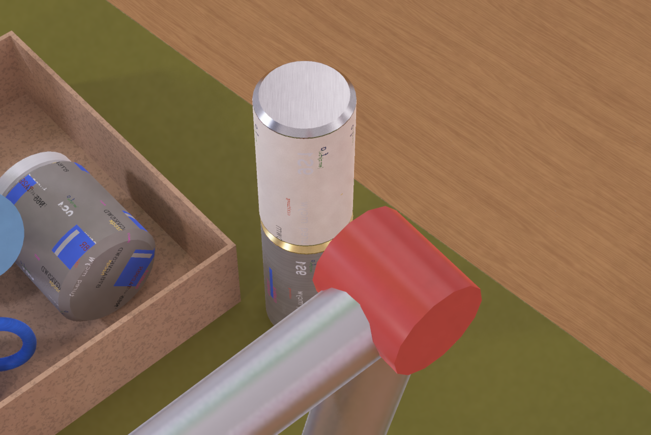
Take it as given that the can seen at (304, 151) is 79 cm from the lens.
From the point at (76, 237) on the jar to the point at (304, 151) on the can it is 22 cm.
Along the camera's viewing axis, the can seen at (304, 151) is 79 cm out.
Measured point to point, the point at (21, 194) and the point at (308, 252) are 23 cm apart.
